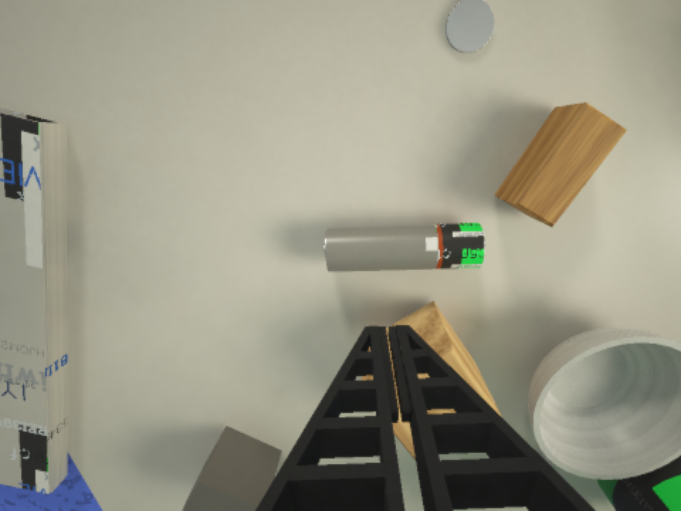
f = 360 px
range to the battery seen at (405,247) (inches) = 6.1
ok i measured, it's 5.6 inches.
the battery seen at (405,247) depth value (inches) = 5.6
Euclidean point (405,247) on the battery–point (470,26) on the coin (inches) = 3.4
